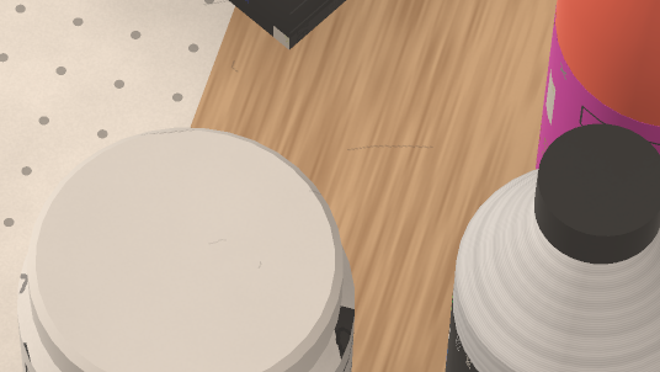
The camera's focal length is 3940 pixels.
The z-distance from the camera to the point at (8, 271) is 105.6 cm.
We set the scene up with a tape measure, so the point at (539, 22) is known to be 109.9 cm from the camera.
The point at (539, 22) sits 109.9 cm from the camera.
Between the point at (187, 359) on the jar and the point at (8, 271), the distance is 16.3 cm.
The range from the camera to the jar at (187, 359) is 90.3 cm.
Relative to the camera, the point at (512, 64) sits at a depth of 109.2 cm.
